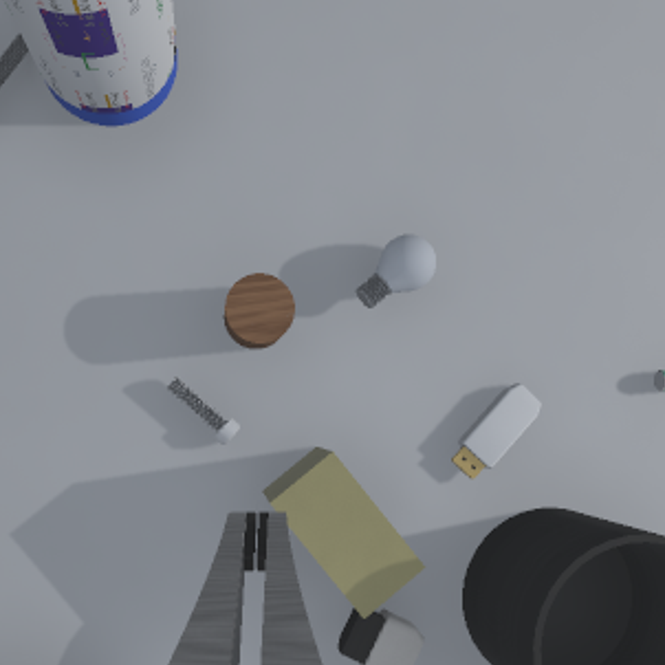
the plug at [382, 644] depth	13.4 inches
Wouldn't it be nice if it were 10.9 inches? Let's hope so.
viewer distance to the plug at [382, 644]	13.4 inches
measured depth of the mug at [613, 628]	14.6 inches
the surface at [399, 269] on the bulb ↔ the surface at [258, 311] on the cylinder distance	2.7 inches
